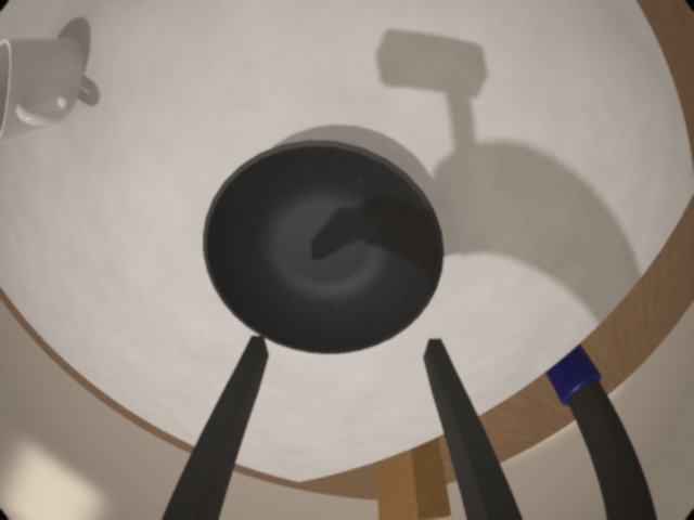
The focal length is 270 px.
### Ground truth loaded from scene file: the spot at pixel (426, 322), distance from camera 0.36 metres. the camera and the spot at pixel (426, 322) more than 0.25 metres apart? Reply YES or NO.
YES.

